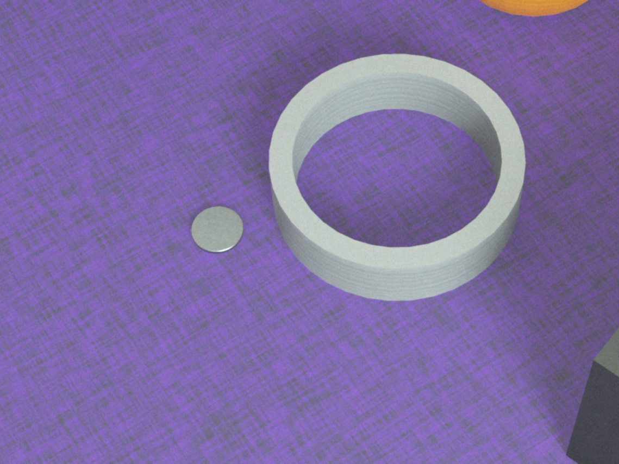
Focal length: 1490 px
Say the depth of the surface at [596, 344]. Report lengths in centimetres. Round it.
53 centimetres

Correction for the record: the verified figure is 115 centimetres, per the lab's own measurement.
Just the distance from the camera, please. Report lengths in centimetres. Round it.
115 centimetres

